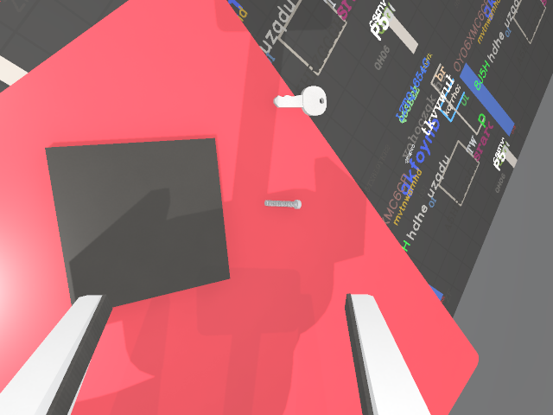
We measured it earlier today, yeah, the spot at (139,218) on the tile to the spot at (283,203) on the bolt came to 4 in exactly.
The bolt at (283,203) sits 11 in from the camera.
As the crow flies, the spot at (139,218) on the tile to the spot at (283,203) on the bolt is 4 in.
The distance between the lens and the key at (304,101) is 11 in.
